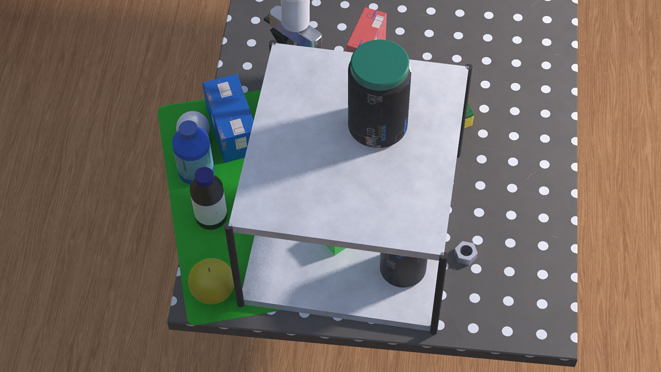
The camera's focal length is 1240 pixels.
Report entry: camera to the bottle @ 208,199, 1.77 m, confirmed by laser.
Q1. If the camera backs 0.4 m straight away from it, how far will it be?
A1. 2.17 m

